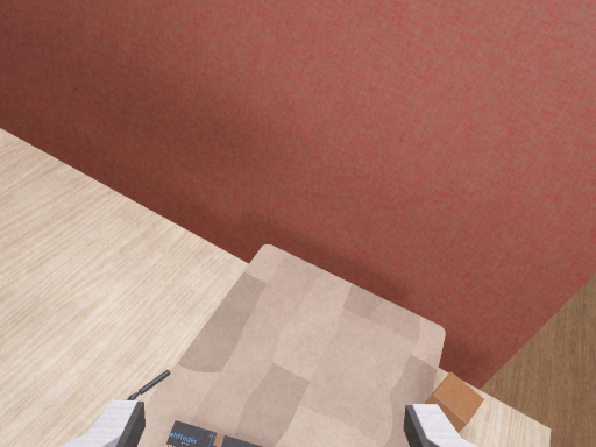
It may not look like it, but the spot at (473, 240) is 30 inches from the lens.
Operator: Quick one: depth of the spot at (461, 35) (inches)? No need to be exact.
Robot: 24 inches
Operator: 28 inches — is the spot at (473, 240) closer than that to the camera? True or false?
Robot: false
